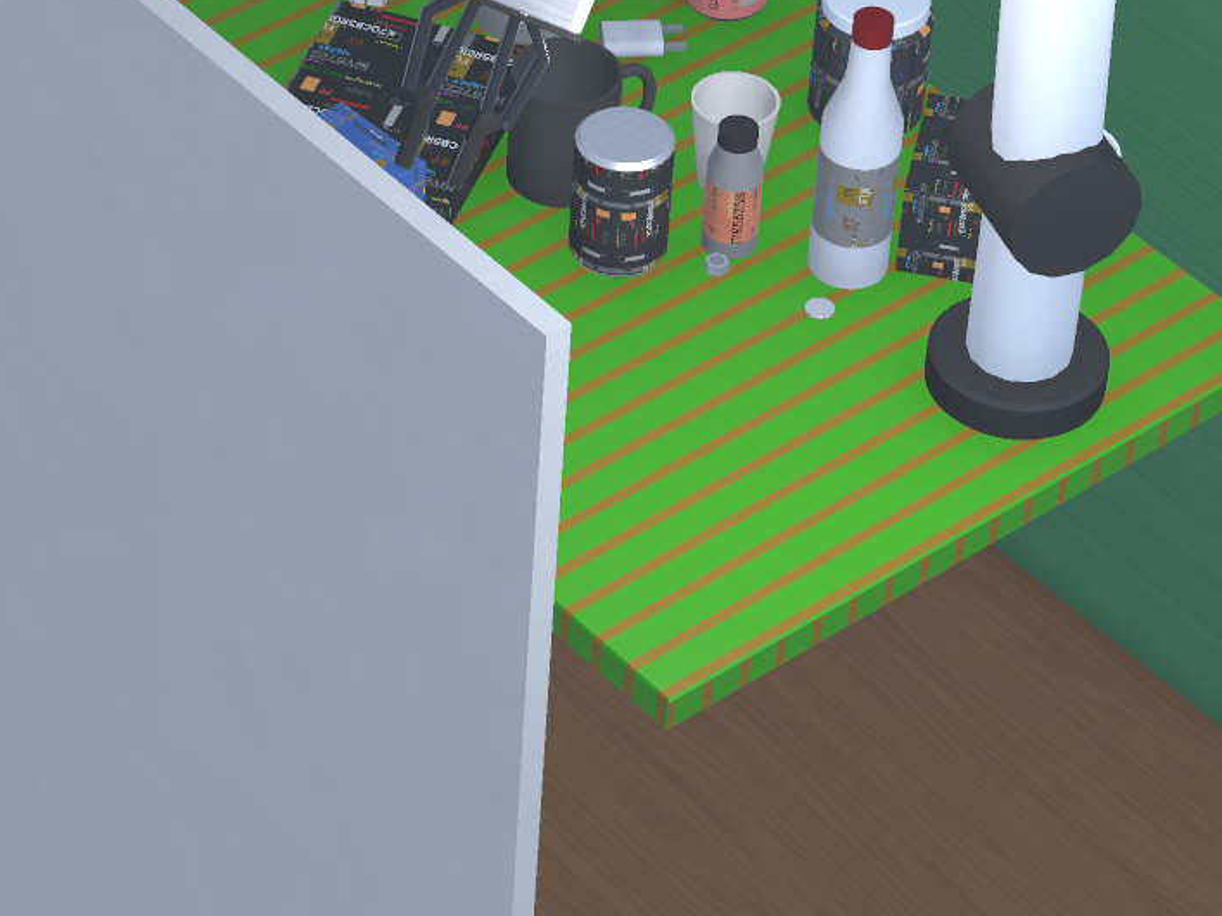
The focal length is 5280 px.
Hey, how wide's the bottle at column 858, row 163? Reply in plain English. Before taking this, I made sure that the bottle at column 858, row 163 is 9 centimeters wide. From what you told me, 9 centimeters.
